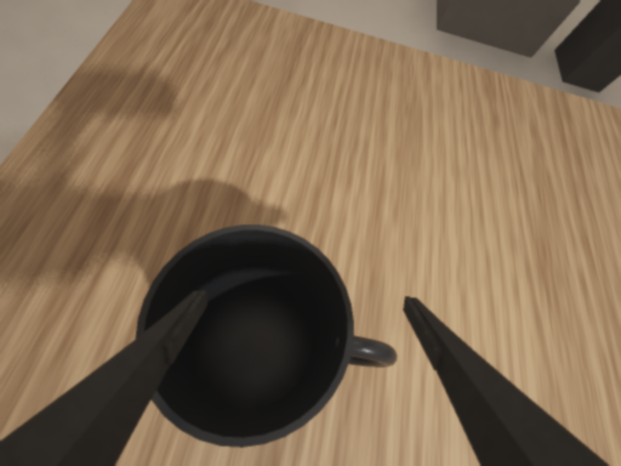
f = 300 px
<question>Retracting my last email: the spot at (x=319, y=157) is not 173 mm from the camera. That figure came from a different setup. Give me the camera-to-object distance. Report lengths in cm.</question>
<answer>30.5</answer>
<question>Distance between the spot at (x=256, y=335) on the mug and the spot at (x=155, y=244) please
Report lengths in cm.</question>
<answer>10.8</answer>
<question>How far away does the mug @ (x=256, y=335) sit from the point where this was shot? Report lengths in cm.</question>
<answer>22.4</answer>
